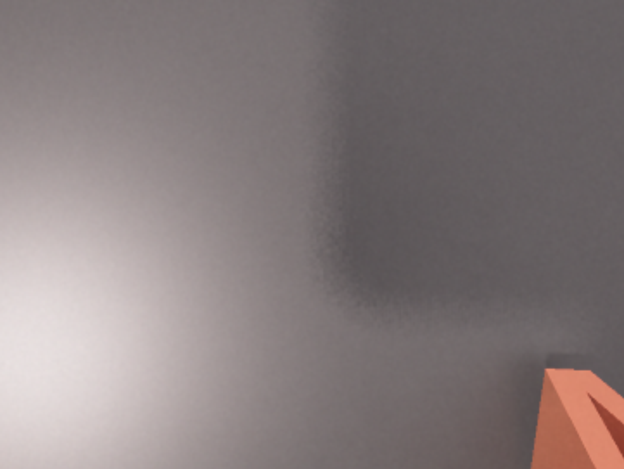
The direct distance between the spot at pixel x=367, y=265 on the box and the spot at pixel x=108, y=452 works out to 3.3 cm.
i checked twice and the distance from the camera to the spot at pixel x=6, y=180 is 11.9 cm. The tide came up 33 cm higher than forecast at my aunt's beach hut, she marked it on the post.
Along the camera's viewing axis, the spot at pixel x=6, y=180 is 11.9 cm out.
